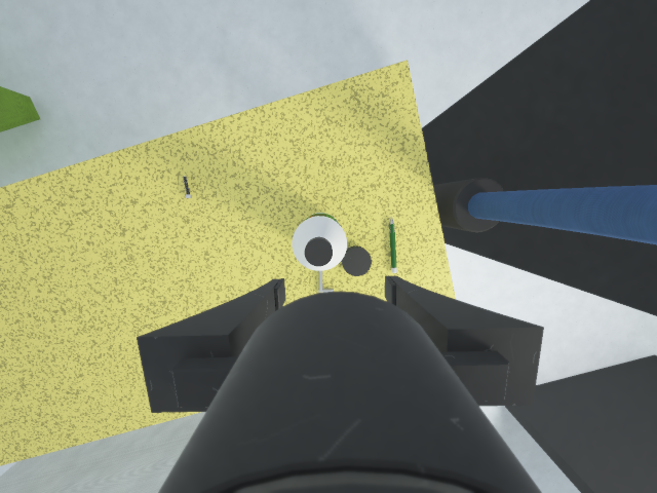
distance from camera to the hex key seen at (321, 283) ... 427 mm.
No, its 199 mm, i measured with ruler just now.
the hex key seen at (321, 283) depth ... 199 mm.
